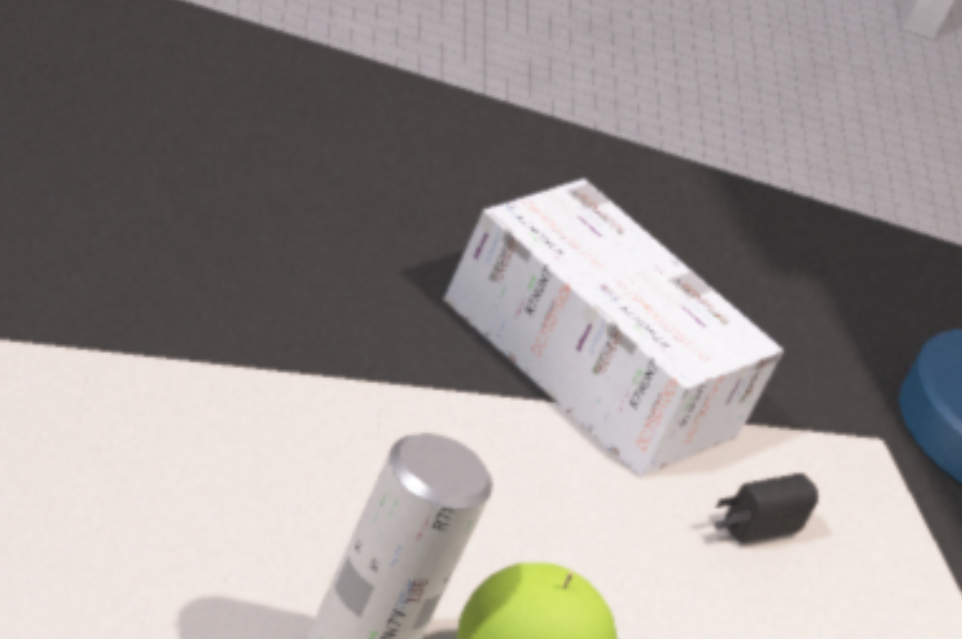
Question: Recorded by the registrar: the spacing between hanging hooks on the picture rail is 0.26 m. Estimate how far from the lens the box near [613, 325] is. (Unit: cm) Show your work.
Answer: True span ≈ 10.9 cm
Endpoints: (551, 393), (669, 255)
Apparent span = √((669 - 551)² + (393 - 255)²) = 182 px
Focal length ≈ 3310 px
Distance = focal length × true span / apparent span = 3310 × 10.9 / 182 = 198.2 cm
